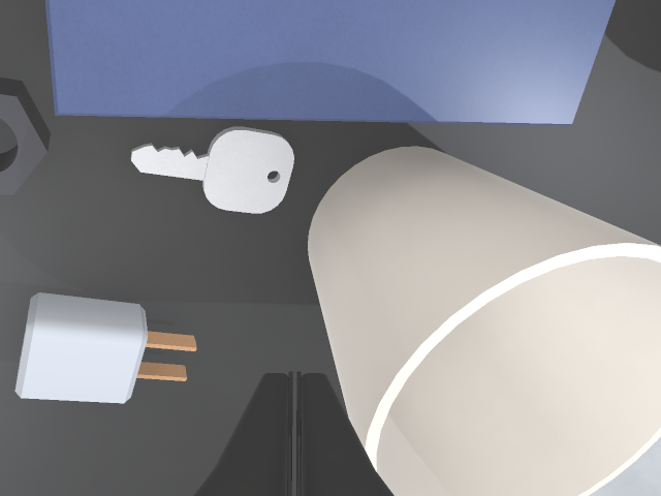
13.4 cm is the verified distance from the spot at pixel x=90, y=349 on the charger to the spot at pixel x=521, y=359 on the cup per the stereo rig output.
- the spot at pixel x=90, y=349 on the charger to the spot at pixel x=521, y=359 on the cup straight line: 13.4 cm
